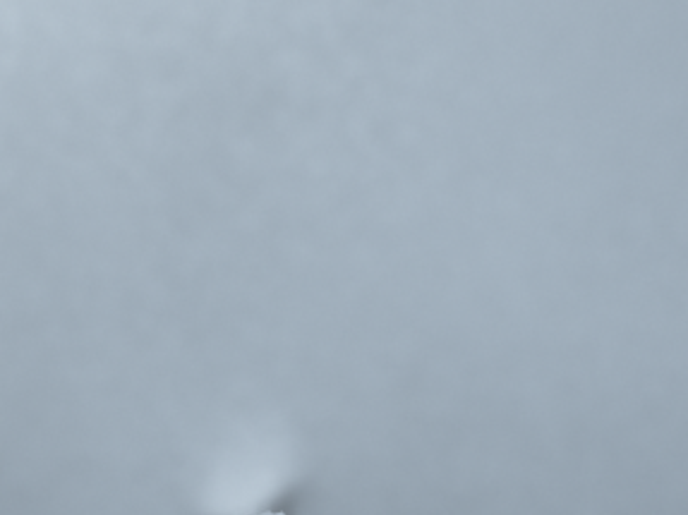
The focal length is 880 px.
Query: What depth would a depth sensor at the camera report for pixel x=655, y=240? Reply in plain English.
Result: Pixel x=655, y=240 has a depth from the camera of 206 mm.
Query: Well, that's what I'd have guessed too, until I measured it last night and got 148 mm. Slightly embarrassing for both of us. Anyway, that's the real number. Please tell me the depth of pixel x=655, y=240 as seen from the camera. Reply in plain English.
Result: The z-distance from the camera to pixel x=655, y=240 is 148 mm.
